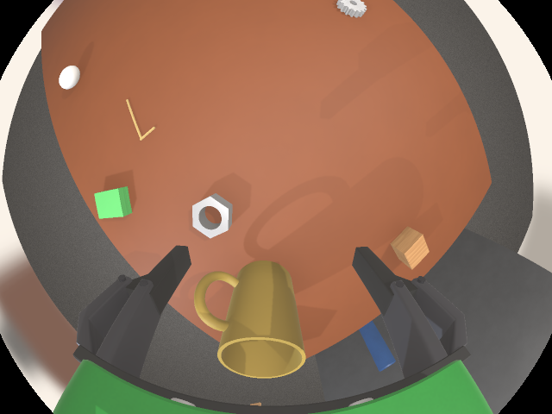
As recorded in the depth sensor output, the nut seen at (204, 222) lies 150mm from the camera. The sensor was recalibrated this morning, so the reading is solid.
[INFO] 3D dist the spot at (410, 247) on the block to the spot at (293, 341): 136mm.
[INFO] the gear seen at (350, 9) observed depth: 103mm.
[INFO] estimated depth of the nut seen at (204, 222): 150mm.
